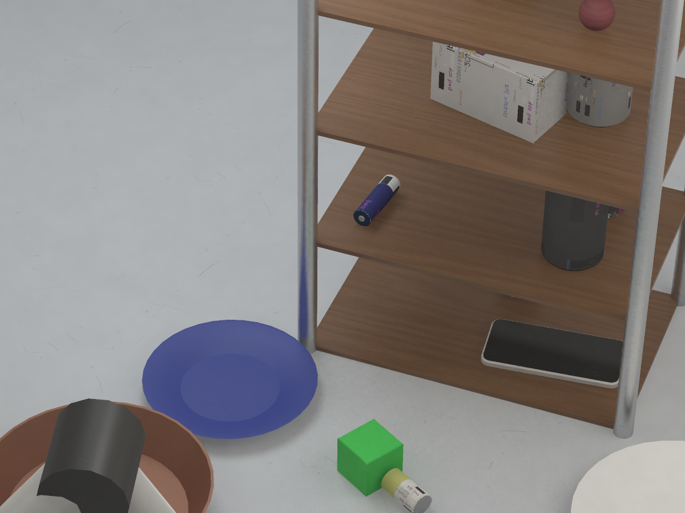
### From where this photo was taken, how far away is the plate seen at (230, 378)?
Around 2.71 metres.

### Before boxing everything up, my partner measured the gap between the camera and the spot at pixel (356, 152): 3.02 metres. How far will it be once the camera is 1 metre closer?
2.02 metres.

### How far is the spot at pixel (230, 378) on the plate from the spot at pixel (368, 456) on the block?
Around 0.22 metres.

